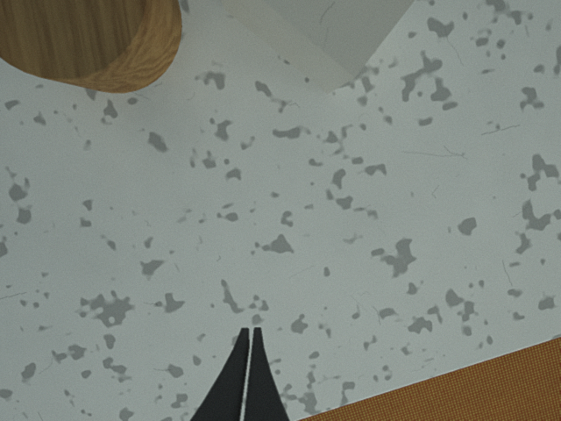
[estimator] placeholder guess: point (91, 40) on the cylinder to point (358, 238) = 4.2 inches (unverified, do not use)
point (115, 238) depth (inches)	7.4
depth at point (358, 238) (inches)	7.5
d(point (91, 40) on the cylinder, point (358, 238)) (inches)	5.1
